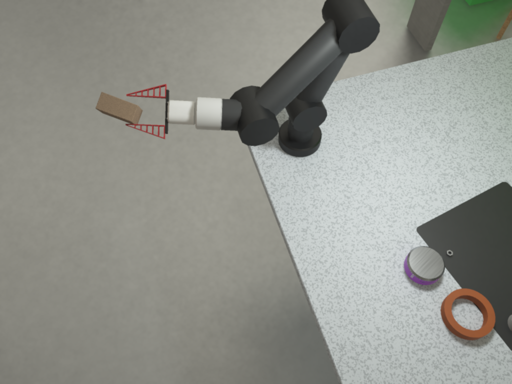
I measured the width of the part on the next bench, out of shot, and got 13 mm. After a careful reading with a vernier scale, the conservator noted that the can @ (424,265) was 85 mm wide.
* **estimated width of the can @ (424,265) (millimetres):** 85
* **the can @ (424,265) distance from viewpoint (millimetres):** 1025
